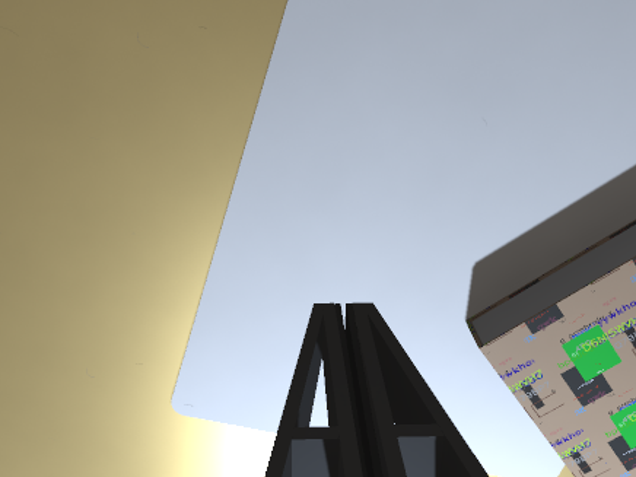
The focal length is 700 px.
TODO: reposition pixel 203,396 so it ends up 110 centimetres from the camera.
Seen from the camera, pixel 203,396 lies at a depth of 39 centimetres.
